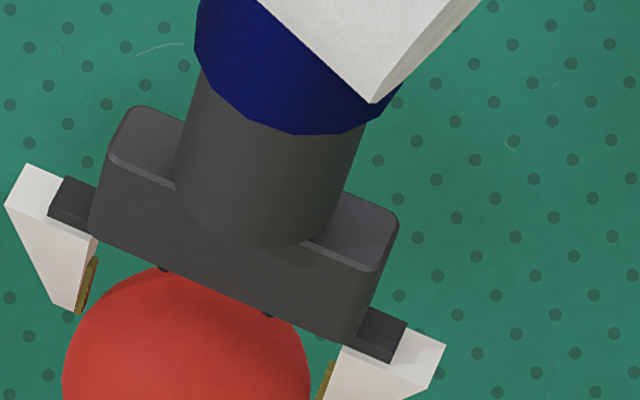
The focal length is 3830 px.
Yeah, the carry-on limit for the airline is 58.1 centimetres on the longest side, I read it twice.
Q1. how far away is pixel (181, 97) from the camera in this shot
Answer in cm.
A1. It's about 139.1 centimetres away.

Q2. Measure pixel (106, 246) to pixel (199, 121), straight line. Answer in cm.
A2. Just about 31.6 centimetres.

